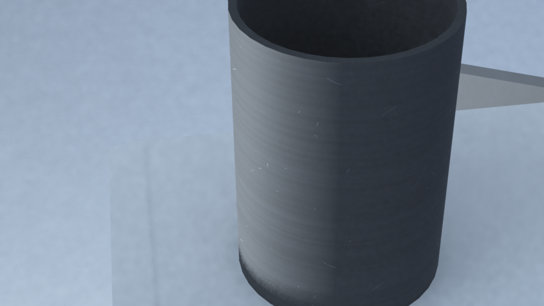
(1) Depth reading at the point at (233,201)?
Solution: 43.2 centimeters
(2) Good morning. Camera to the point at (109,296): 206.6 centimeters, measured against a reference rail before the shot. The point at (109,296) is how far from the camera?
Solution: 206.6 centimeters
